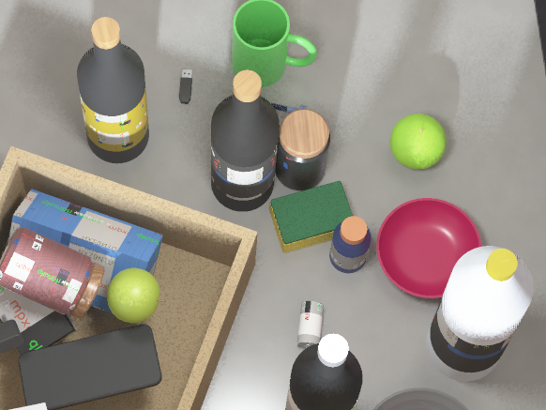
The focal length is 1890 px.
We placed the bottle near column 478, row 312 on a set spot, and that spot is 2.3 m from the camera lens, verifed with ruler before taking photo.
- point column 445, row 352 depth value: 2.48 m.
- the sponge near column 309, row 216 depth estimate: 2.59 m.
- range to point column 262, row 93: 2.7 m.
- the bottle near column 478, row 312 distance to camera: 2.3 m.
